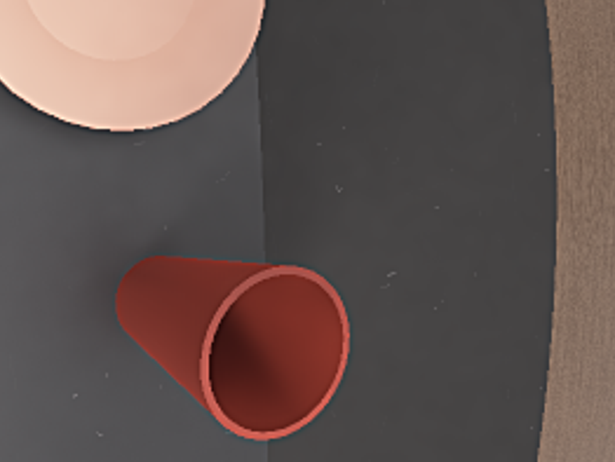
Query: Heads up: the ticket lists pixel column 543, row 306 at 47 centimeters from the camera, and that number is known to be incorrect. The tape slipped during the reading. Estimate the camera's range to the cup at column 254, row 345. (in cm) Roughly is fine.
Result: It's about 29 centimeters away.
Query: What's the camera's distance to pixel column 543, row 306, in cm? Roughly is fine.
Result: About 55 centimeters from the camera.
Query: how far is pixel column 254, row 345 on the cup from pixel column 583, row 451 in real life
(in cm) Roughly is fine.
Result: Around 221 centimeters.
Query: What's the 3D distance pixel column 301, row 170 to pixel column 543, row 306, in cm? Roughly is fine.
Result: It's about 29 centimeters.
